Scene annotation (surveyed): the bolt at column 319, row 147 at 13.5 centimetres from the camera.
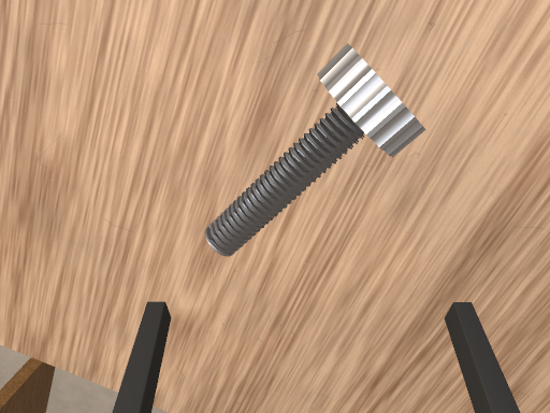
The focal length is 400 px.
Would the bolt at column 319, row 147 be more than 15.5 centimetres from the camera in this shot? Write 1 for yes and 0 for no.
0
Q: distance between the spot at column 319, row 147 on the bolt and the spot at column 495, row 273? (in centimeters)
10
